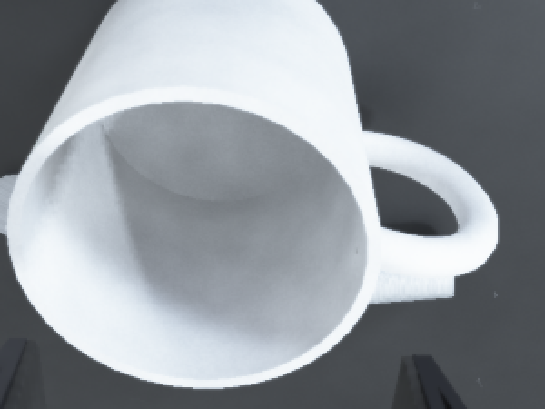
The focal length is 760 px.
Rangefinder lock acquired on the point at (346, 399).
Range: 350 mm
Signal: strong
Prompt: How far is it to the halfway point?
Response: 175 mm

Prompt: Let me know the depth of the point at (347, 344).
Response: 331 mm

